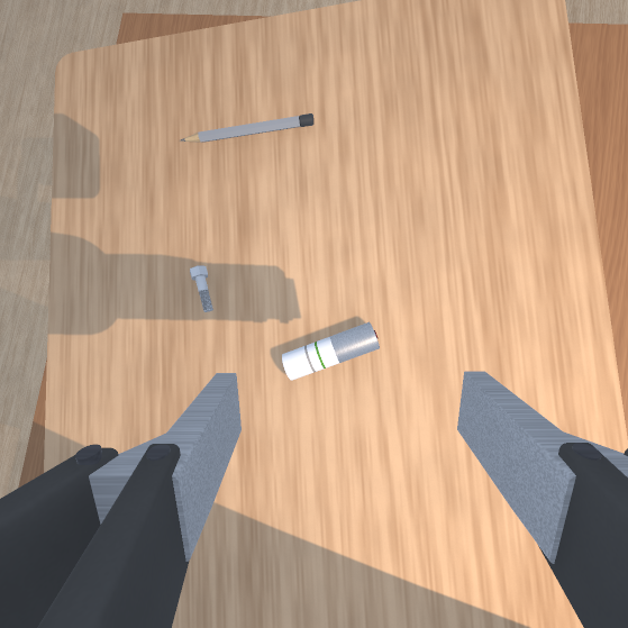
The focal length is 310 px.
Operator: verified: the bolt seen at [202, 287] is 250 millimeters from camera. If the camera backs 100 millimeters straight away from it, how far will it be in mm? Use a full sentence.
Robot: That comes to 350 millimeters.
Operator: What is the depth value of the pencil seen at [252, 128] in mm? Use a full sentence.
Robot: The range from the camera to the pencil seen at [252, 128] is 259 millimeters.
